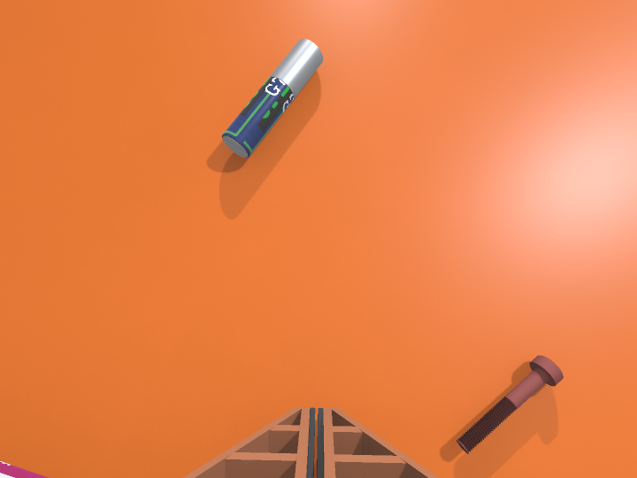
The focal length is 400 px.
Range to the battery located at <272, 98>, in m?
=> 0.125 m.
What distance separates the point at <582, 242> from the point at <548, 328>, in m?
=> 0.029 m.
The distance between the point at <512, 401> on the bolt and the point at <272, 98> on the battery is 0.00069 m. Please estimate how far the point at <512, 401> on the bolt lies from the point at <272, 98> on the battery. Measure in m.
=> About 0.109 m, going by the photo. Is 0.00069 m a typo?
